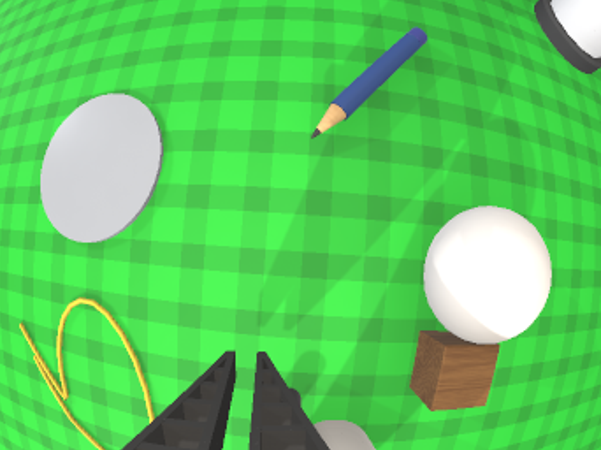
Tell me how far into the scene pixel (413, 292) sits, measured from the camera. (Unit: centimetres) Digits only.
16.4
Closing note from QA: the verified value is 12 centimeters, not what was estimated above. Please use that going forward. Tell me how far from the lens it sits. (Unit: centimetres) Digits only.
12
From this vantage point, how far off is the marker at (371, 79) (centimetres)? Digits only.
11.9
